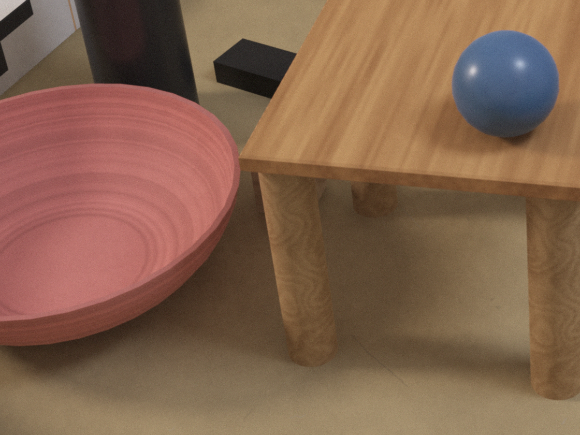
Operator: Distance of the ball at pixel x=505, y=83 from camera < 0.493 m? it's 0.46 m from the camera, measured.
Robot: yep
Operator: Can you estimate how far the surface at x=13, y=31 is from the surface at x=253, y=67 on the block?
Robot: Straight line: 0.127 m.
